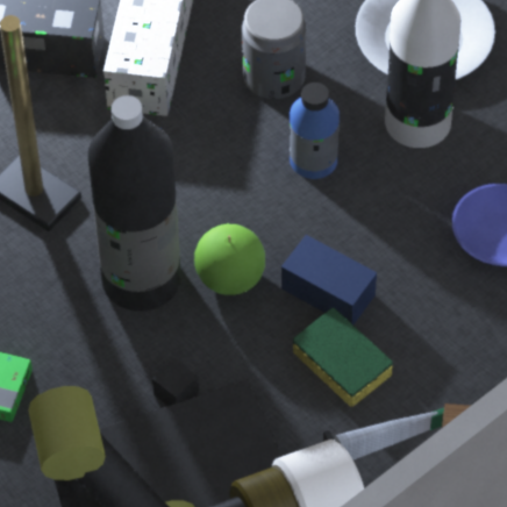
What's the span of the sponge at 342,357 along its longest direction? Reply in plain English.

0.1 m end to end.

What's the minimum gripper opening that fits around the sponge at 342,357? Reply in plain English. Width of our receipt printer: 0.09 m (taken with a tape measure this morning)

Approximately 0.06 m.

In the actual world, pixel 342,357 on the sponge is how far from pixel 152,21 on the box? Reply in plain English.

Roughly 0.47 m in a straight line.

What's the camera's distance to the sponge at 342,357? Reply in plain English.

Roughly 2.45 m from the viewpoint.

